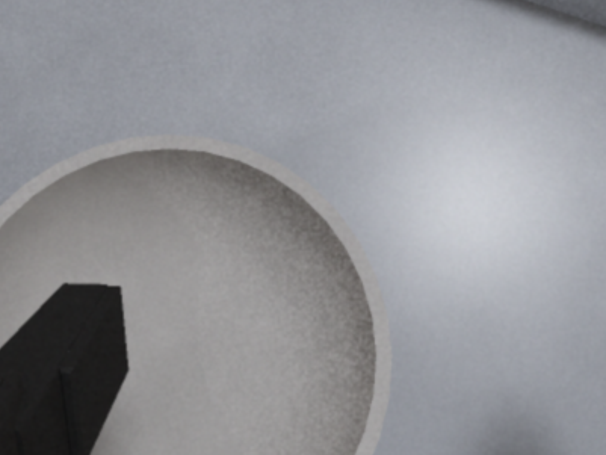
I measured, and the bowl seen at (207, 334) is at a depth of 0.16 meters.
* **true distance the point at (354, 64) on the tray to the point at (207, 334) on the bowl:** 0.06 meters.
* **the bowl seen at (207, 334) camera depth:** 0.16 meters.
